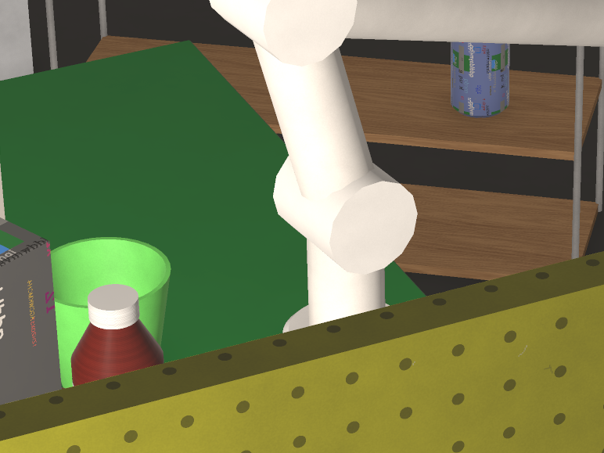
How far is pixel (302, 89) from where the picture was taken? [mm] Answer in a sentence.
Pixel (302, 89) sits 1715 mm from the camera.
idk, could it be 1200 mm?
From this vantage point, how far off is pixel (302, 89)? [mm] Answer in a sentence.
The range from the camera to pixel (302, 89) is 1715 mm.
